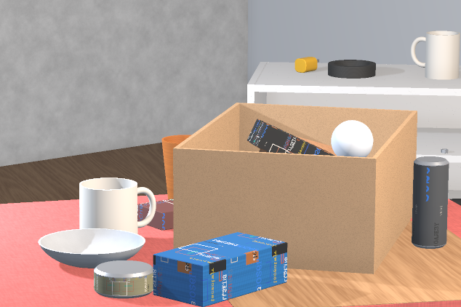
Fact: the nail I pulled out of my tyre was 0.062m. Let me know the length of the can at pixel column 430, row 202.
~0.14m

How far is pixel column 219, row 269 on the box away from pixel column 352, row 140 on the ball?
~0.51m

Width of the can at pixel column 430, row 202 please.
~0.05m

